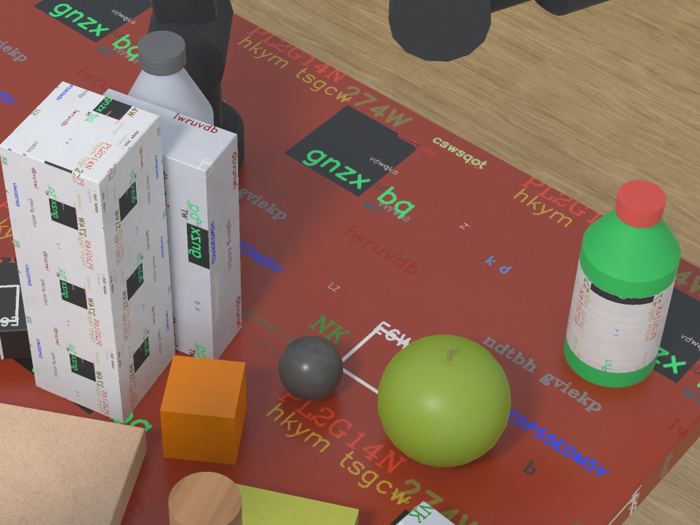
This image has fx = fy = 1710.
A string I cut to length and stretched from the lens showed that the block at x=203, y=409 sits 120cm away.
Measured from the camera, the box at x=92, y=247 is 113cm away.
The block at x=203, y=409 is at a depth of 120cm.
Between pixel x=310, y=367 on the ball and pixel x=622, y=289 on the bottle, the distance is 23cm.
